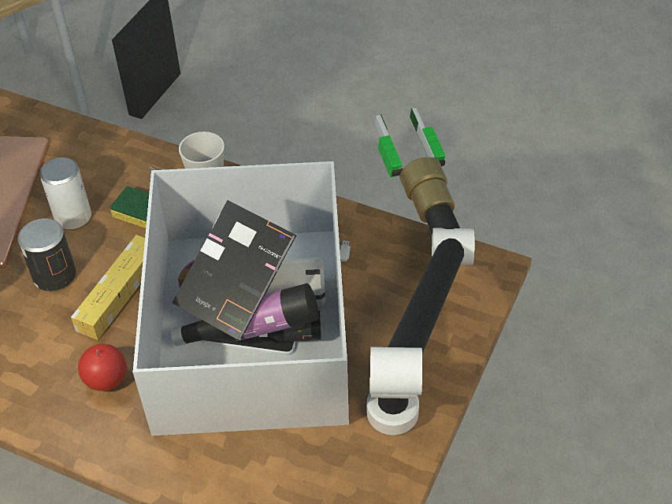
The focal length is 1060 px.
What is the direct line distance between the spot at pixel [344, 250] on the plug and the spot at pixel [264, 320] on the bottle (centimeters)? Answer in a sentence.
The spot at pixel [344, 250] on the plug and the spot at pixel [264, 320] on the bottle are 27 cm apart.

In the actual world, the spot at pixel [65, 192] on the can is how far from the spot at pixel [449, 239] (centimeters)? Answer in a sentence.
A straight line from the spot at pixel [65, 192] on the can to the spot at pixel [449, 239] would be 66 cm long.

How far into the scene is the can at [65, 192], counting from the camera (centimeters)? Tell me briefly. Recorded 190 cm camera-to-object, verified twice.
The can at [65, 192] is at a depth of 190 cm.

